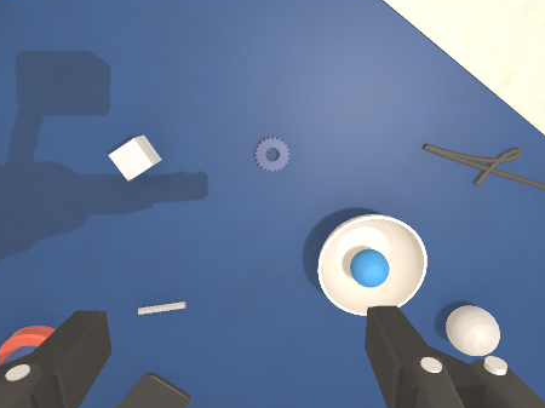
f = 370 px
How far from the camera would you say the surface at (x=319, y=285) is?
0.451 metres.
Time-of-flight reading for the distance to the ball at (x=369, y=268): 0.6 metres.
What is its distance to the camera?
0.6 metres.
